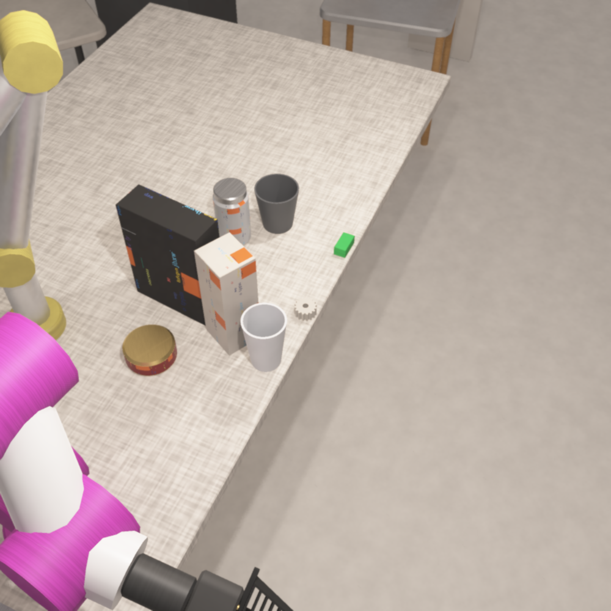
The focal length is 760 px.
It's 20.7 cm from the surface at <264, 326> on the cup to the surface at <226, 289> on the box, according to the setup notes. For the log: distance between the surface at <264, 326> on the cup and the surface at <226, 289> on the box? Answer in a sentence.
The segment joining the surface at <264, 326> on the cup and the surface at <226, 289> on the box has a length of 20.7 cm.
